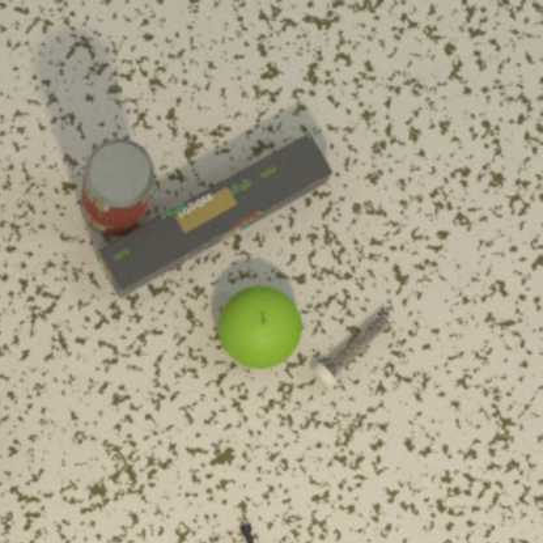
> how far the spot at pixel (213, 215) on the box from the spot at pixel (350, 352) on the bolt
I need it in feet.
roughly 0.5 ft
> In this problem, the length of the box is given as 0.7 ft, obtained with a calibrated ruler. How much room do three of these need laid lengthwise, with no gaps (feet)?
2.1 ft
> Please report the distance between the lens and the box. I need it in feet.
roughly 8.4 ft
